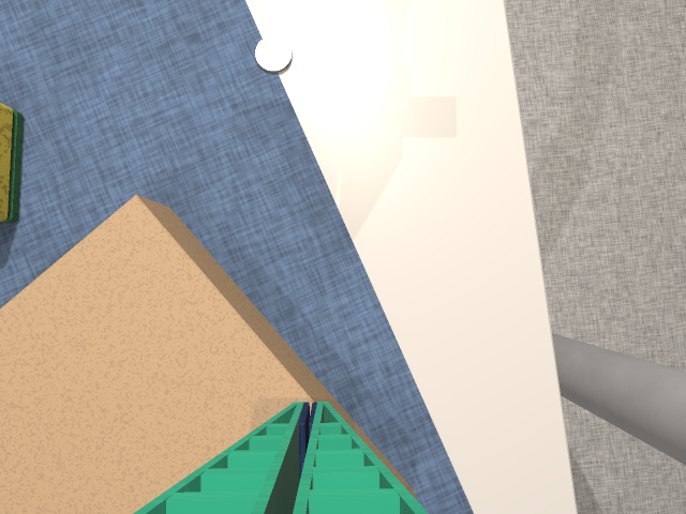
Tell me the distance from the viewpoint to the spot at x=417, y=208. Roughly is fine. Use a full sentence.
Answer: The distance between the lens and the spot at x=417, y=208 is 22cm.
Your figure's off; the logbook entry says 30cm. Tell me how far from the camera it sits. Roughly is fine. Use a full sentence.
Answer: Seen from the camera, the spot at x=417, y=208 lies at a depth of 30cm.
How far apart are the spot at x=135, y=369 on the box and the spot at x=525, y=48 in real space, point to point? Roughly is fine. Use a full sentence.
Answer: The direct distance between the spot at x=135, y=369 on the box and the spot at x=525, y=48 works out to 145cm.
